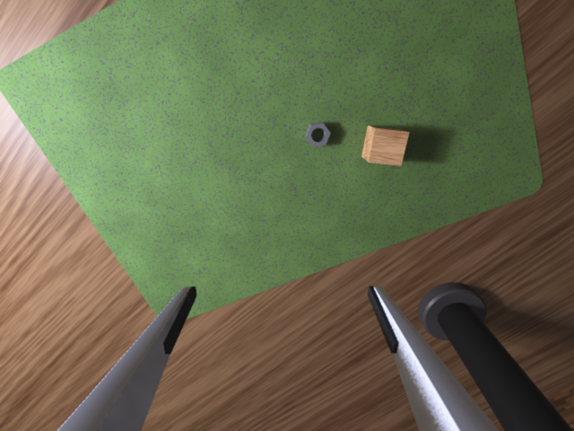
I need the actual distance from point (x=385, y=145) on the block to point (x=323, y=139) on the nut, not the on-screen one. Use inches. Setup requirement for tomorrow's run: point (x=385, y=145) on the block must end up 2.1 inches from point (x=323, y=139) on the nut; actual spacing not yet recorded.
2.8 inches.
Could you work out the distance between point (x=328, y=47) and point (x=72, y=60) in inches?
11.6 inches.
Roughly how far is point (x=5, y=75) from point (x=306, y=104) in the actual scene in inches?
14 inches.
